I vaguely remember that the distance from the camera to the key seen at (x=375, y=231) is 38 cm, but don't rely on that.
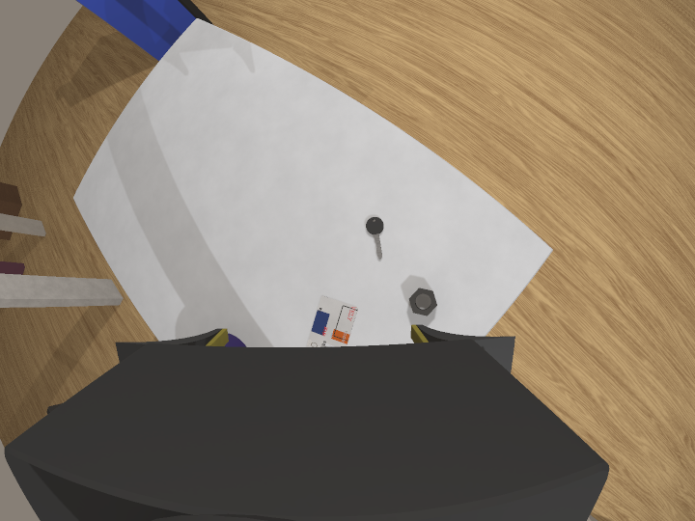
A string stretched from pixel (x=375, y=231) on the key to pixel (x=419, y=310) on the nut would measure 12 cm.
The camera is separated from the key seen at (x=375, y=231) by 45 cm.
